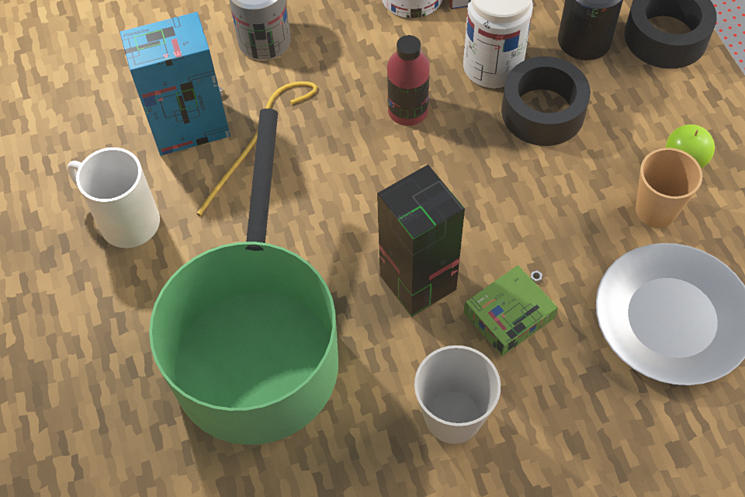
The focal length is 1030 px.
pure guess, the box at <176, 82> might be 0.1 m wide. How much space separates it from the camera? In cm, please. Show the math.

Actual span ≈ 9.5 cm
Endpoints: (138, 94), (215, 73)
Span in the image = √((215 - 138)² + (94 - 73)²) = 80 px
Depth = focal length × actual span / span in the image = 1030 × 9.5 / 80 = 122.3 cm
